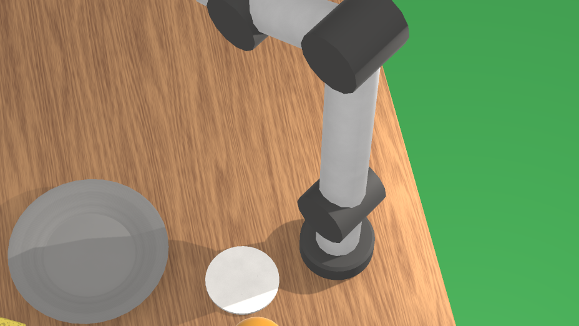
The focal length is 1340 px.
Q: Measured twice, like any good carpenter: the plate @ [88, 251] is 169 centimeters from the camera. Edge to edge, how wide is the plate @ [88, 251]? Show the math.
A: Depth ≈ 169.0 cm (your figure)
Edges: (8, 251), (168, 251)
Apparent size = 168 − 8 = 160 px
True size = depth × apparent size / focal length = 169.0 × 160 / 1340 = 20.2 cm
